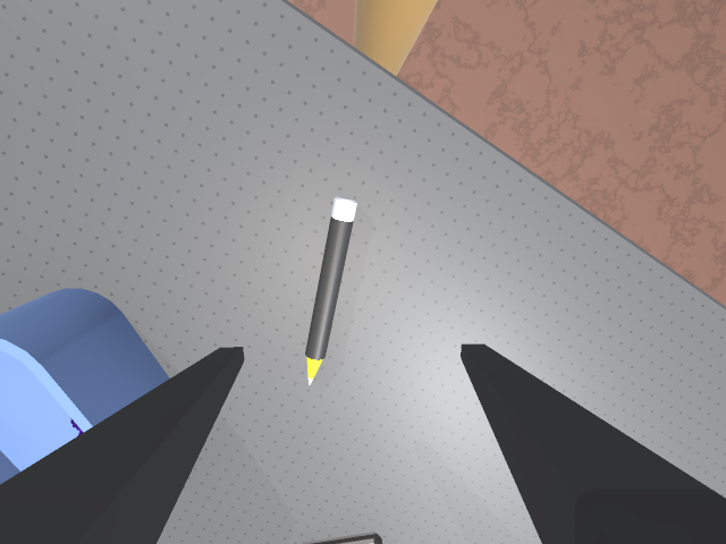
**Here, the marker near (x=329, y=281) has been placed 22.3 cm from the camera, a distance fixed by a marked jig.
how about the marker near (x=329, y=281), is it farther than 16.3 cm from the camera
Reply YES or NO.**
YES

